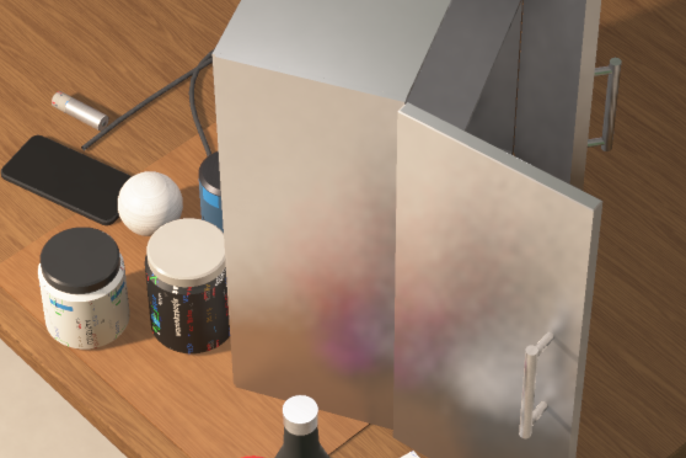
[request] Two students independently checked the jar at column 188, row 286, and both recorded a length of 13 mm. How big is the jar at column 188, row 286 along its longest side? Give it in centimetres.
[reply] Roughly 13 centimetres. The 13 mm figure must have the wrong number or unit.
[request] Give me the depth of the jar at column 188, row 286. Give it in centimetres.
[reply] Approximately 239 centimetres.
